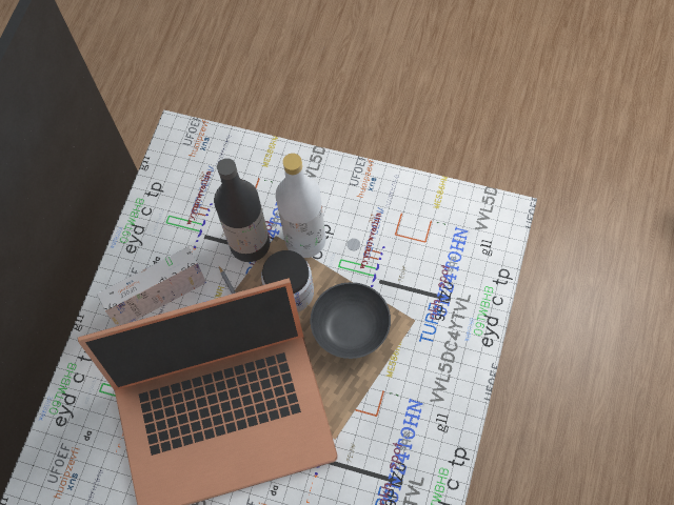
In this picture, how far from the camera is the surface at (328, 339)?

1.7 m.

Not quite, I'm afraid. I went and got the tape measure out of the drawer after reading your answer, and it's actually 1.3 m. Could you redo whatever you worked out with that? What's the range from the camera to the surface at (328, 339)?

1.3 m.

